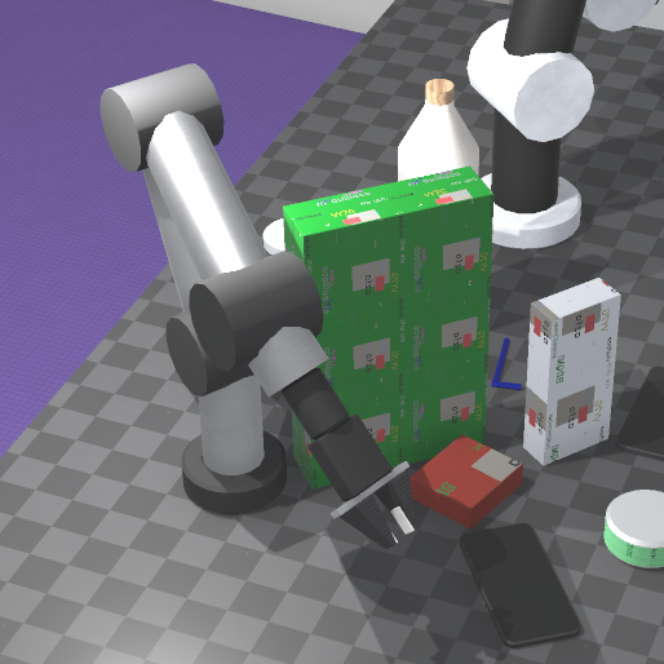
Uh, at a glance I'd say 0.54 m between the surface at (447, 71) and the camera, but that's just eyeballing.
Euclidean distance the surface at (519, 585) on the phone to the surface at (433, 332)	0.27 m
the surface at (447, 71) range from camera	2.67 m
